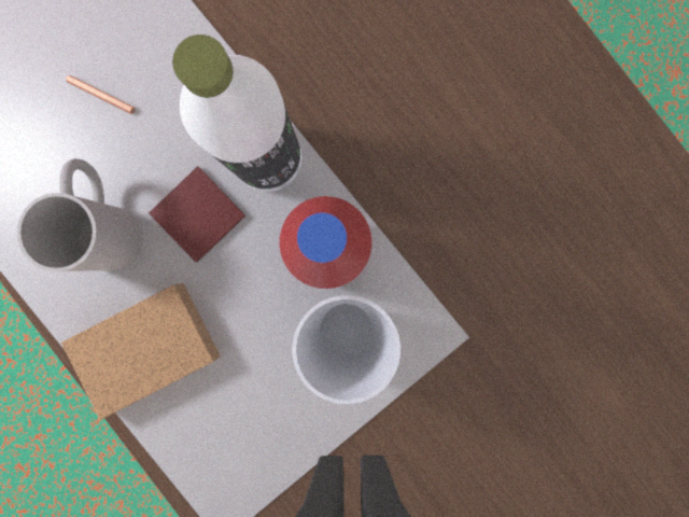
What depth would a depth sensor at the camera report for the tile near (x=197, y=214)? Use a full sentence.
In camera coordinates, the tile near (x=197, y=214) has a depth of 46.6 centimeters.
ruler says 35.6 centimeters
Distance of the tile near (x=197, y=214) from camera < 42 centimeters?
yes
